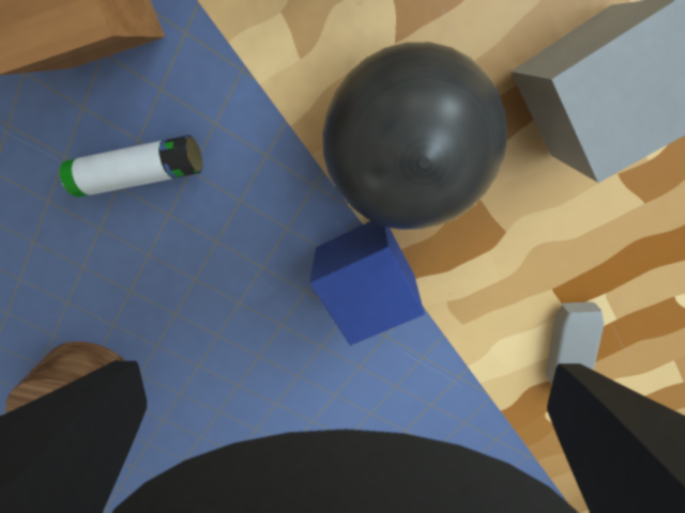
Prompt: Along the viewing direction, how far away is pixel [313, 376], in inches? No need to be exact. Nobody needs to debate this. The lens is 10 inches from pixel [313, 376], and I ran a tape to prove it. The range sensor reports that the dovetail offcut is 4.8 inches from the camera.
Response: 10 inches

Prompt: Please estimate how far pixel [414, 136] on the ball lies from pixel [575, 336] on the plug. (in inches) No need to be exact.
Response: about 6 inches

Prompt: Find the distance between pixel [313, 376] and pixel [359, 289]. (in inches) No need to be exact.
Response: about 4 inches

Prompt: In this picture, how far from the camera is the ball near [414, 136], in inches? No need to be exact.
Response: about 5 inches

